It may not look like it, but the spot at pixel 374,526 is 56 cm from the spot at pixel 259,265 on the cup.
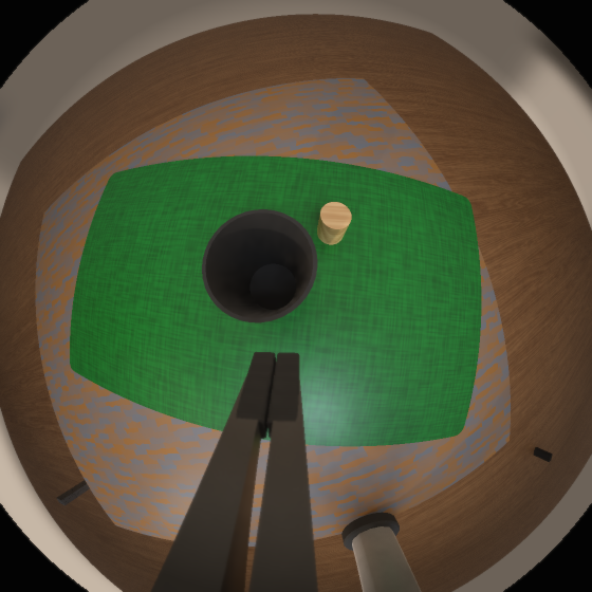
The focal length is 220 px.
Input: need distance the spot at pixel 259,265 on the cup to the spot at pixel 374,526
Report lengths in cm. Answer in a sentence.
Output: It comes to 56 cm.
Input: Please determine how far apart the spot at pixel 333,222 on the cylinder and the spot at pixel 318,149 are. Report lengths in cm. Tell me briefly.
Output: 21.7 cm
